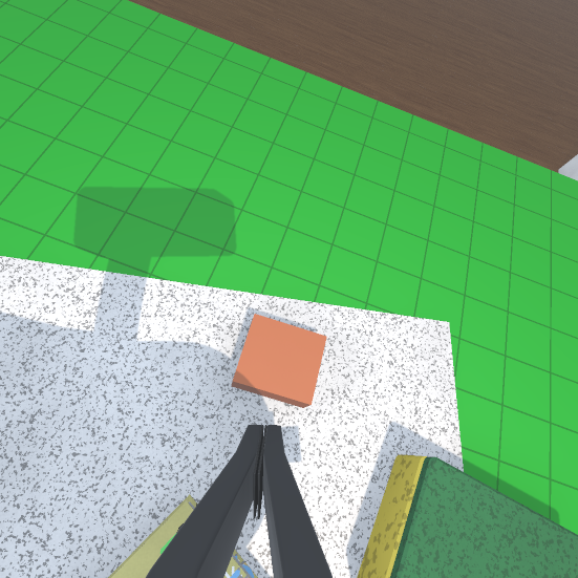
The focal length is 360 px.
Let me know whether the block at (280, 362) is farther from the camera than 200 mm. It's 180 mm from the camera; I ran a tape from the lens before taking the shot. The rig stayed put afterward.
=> No
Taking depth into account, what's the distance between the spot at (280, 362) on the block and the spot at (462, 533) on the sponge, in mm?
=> Roughly 103 mm
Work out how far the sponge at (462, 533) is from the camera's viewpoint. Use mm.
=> Roughly 149 mm
